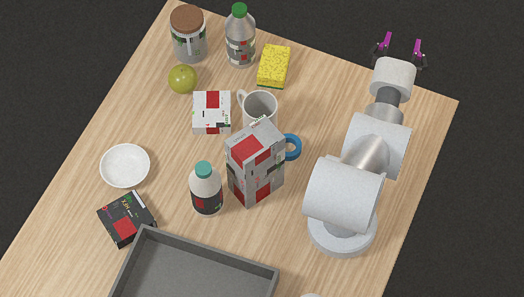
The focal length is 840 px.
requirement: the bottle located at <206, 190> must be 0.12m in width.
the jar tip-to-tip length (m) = 0.13
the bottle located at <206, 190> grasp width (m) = 0.06
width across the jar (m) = 0.07
